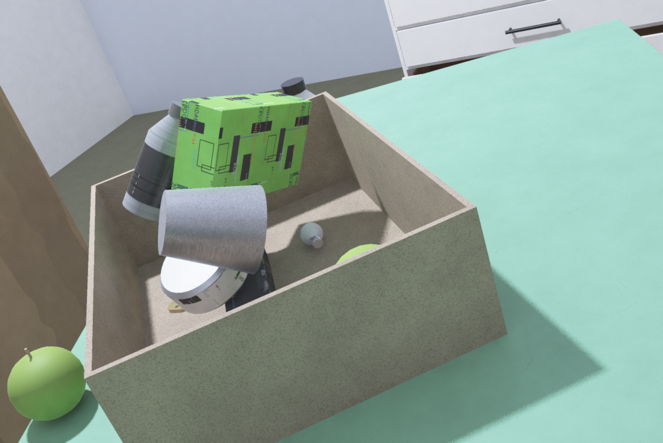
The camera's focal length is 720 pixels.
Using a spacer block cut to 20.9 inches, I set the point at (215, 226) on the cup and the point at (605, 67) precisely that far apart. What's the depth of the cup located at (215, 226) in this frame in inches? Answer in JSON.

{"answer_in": 18.7}

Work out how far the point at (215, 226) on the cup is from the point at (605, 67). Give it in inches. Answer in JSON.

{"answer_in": 20.9}

